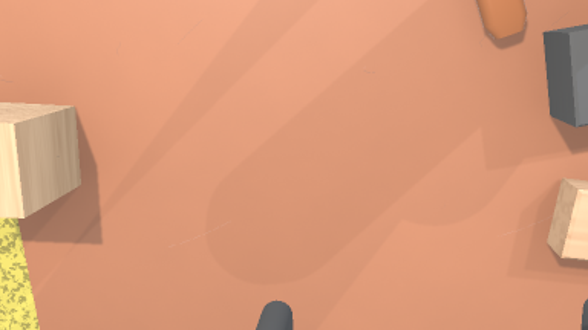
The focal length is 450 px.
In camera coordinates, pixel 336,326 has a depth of 8.9 inches.
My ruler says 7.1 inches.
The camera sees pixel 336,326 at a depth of 7.1 inches.
